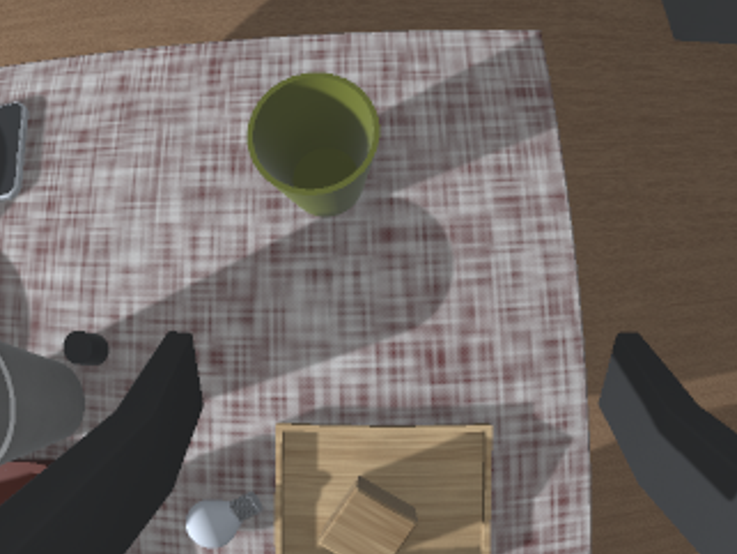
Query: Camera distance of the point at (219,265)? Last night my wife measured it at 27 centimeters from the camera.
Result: 27 centimeters
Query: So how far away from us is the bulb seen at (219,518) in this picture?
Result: 23 centimeters
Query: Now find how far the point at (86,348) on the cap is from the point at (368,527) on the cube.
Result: 15 centimeters
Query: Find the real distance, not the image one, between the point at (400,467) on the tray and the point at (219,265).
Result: 13 centimeters
